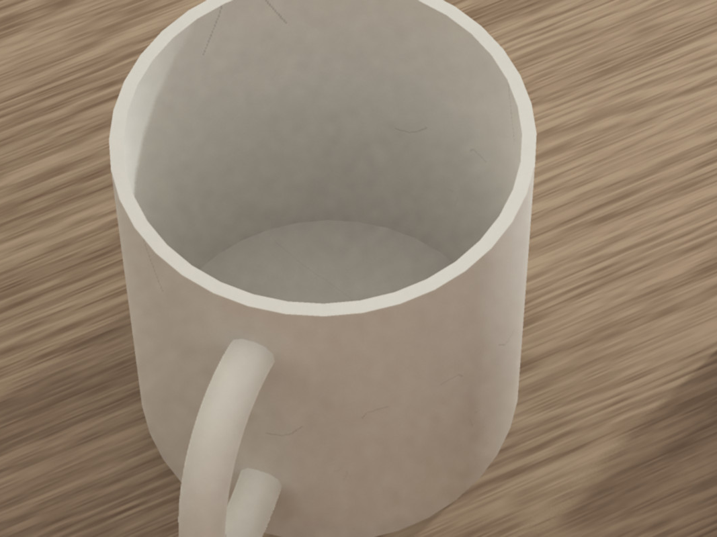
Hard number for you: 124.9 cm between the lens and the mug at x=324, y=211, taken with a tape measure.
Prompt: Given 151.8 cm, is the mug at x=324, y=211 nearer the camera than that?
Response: yes

